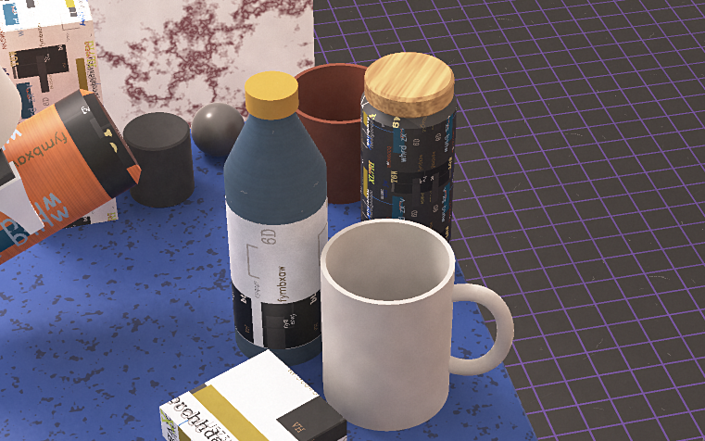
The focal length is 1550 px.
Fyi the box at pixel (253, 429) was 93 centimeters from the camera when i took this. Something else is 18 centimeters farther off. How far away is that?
111 centimeters

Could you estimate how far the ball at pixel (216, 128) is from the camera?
116.7 centimeters

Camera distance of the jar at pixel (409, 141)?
100.9 centimeters

